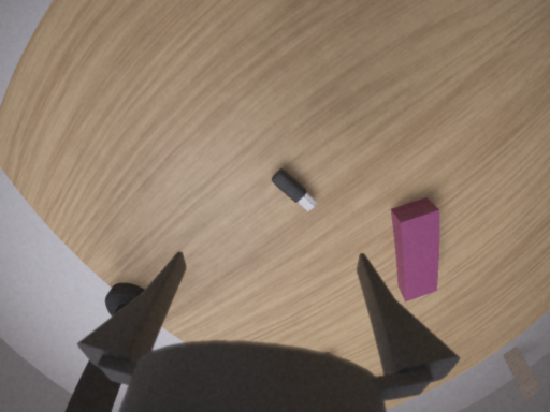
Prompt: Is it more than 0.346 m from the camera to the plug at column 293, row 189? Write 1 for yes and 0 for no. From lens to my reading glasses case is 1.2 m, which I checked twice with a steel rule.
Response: 0

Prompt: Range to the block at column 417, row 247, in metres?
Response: 0.251

